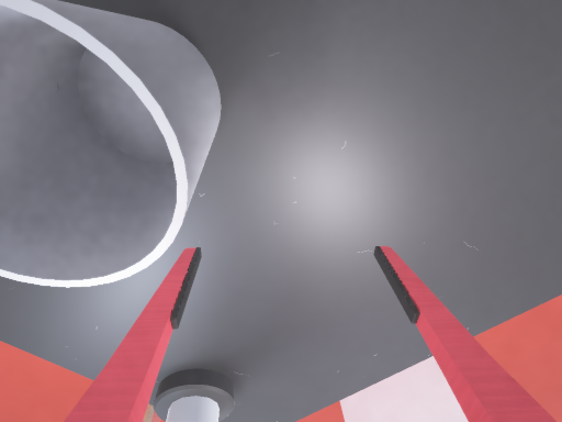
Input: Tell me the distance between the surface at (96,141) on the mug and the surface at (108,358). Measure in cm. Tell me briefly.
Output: Close to 24 centimetres.
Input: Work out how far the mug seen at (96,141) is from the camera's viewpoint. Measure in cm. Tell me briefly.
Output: 17.2 centimetres.
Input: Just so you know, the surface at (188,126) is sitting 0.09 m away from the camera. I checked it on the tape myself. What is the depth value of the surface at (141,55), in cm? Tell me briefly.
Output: 7.9 centimetres.
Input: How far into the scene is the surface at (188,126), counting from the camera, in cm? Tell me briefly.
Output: The stated value is 9 centimetres.
